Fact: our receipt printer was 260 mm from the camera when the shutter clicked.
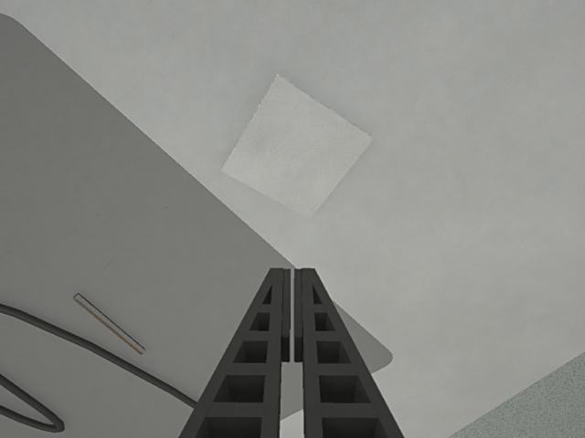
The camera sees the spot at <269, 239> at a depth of 242 mm.
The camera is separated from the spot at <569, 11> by 177 mm.
